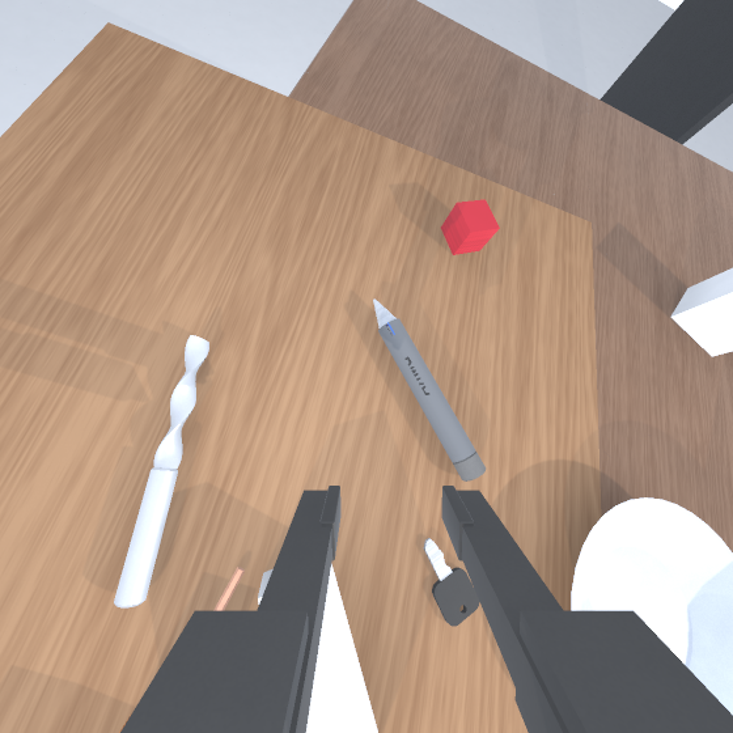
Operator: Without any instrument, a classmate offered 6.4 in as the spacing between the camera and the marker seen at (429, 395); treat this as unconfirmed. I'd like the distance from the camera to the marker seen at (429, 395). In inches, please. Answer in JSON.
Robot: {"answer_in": 7.8}
